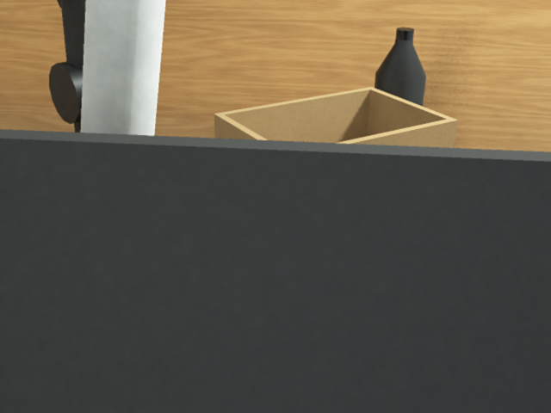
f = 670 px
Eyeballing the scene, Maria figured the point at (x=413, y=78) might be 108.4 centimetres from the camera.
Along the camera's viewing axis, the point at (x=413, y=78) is 114 centimetres out.
